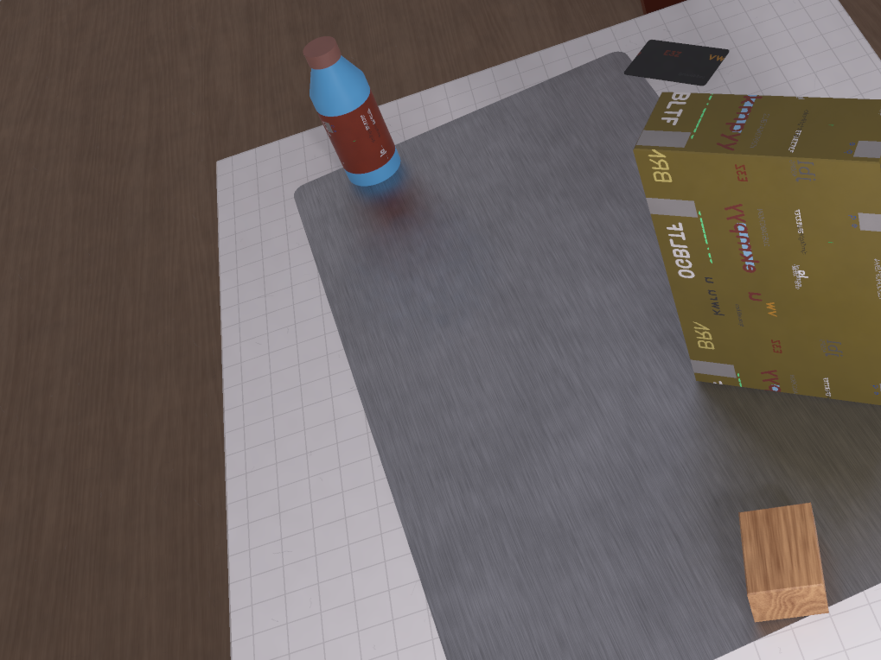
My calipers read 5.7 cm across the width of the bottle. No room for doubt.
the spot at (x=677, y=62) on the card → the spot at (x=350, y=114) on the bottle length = 34.6 cm
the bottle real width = 5.7 cm
